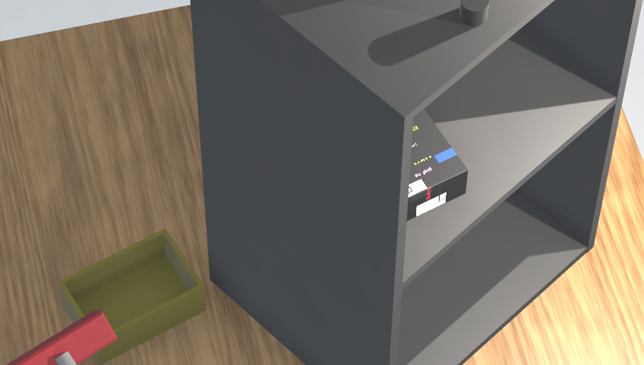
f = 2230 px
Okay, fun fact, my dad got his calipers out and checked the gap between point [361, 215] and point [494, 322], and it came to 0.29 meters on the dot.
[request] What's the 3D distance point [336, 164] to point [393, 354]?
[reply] 0.19 meters
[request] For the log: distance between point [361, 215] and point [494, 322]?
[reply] 0.29 meters
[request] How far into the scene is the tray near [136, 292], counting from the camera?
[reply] 1.74 meters
